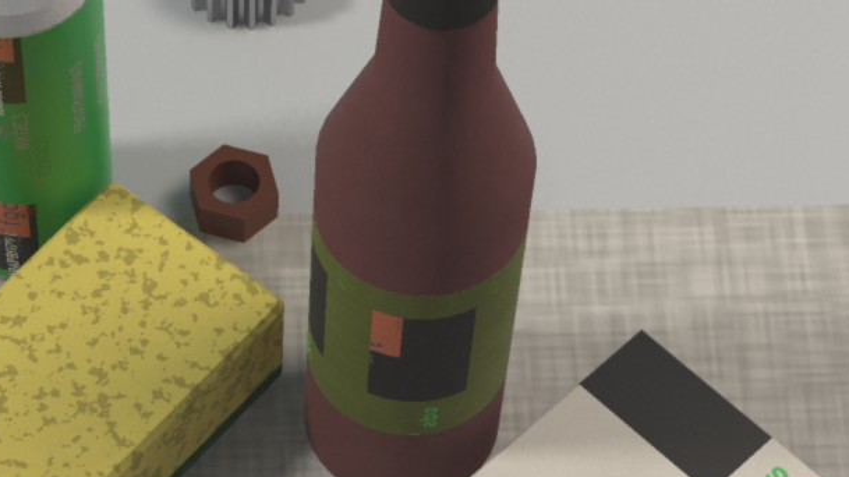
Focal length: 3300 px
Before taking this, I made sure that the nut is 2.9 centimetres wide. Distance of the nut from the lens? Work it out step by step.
Real size = 2.9 cm (your figure)
Endpoints: (190, 193), (278, 193)
Size in pixels = 278 − 190 = 88 px
Depth = focal length × real size / size in pixels = 3300 × 2.9 / 88 = 108.8 cm
